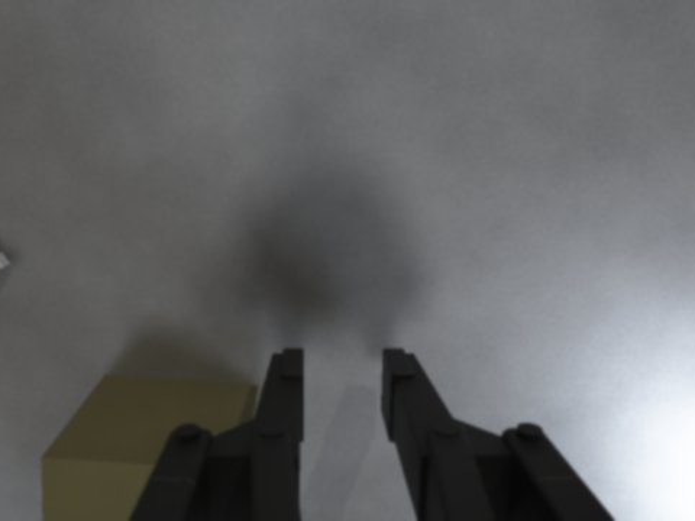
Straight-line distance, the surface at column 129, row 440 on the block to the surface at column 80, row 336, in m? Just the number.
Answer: 0.043
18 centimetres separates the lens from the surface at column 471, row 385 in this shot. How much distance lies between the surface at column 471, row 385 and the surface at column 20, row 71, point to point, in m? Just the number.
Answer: 0.147
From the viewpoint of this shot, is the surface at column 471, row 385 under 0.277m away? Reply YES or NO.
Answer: YES
